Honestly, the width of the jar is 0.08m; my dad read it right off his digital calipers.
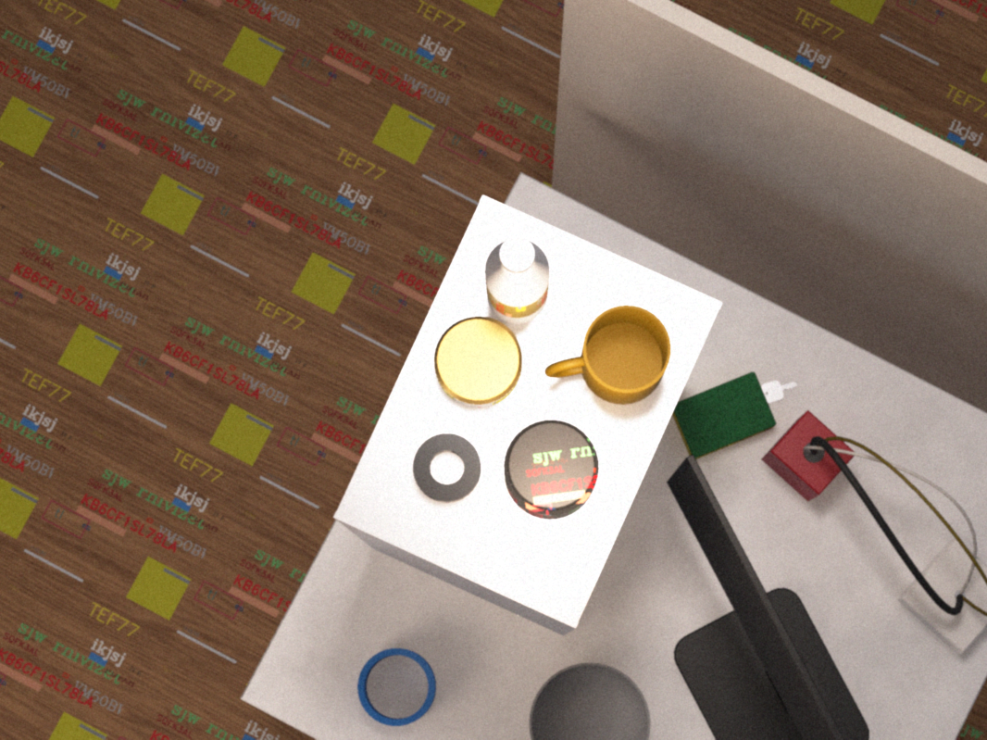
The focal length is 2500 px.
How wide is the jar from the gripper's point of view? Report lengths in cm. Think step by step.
Actual span = 8.0 cm, as given
No estimate is needed, so the answer is 8.0 cm.
